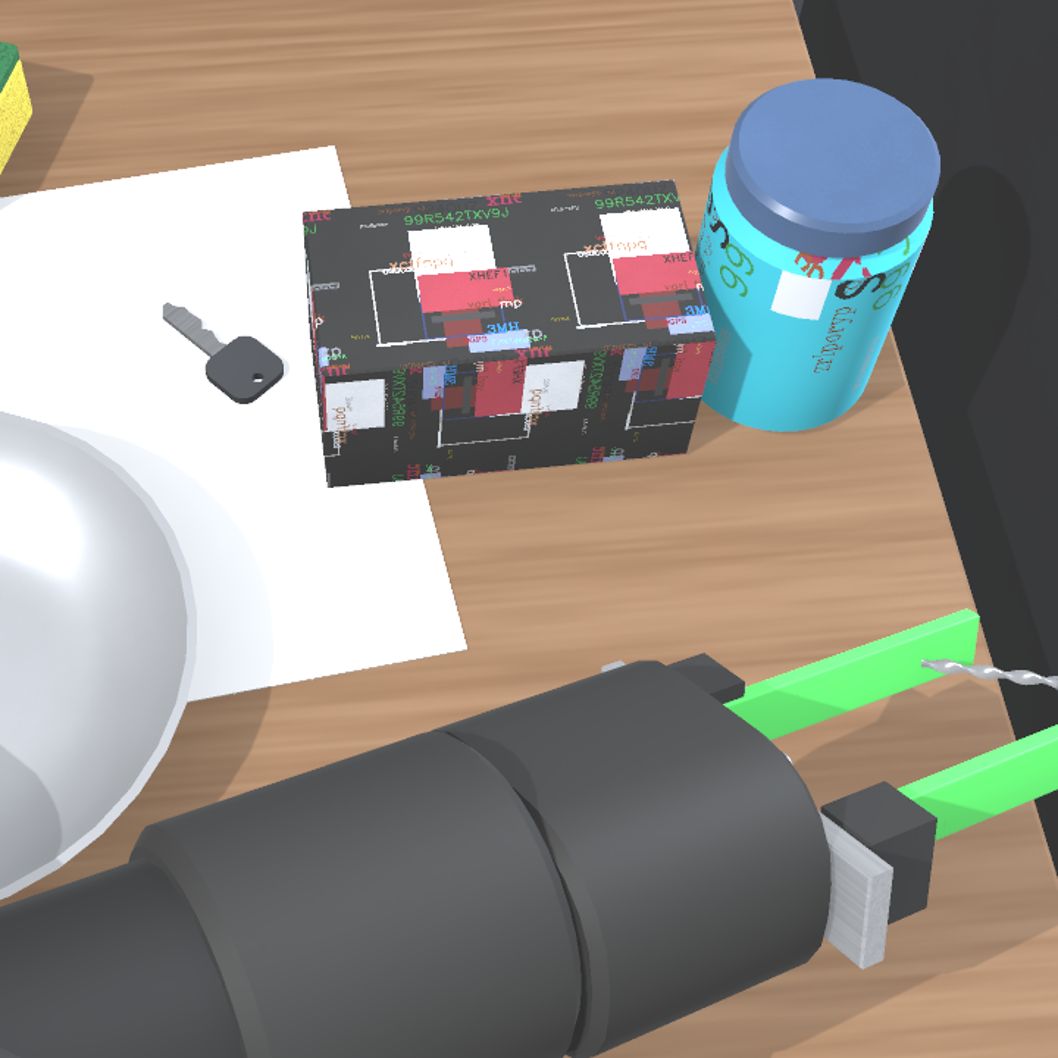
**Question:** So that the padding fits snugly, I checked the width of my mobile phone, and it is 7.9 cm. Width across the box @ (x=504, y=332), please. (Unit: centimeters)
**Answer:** My estimate is 12.3 cm.

